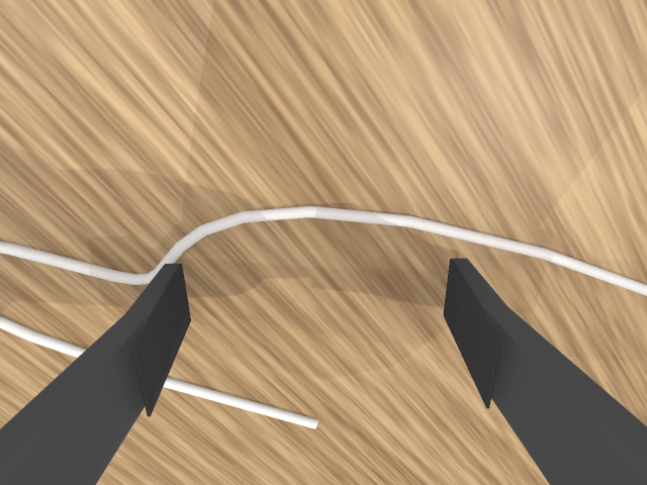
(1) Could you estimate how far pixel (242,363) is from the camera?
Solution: Its depth is about 0.16 m.
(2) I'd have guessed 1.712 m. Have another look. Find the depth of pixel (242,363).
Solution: Estimated at 0.16 m.
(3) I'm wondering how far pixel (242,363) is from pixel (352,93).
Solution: My estimate is 0.099 m.
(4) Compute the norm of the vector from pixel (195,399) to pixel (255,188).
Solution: approx 0.086 m
